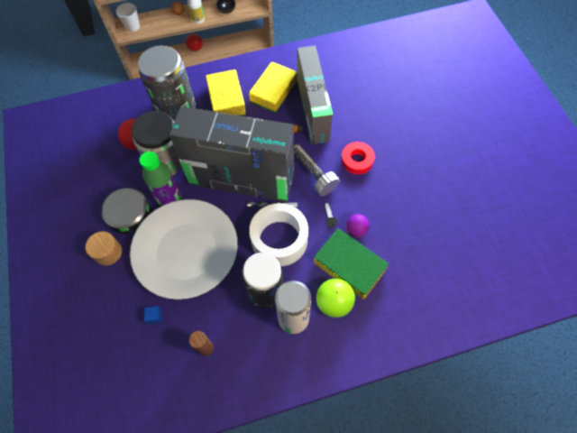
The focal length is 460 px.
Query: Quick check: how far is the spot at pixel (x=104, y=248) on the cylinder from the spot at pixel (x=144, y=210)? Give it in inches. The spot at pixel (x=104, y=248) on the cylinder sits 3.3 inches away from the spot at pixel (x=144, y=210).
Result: 3.3
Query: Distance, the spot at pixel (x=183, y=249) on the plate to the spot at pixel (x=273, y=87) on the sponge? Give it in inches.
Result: 13.3
